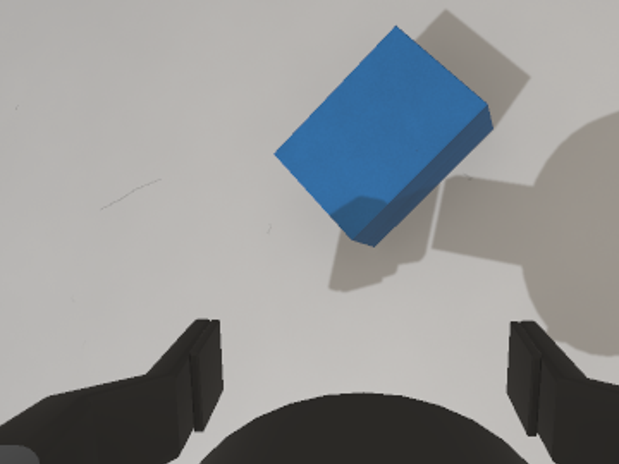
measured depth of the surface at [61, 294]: 22.5 centimetres.
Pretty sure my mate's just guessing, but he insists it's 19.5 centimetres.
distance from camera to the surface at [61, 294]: 22.5 centimetres.
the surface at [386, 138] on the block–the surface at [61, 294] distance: 15 centimetres.
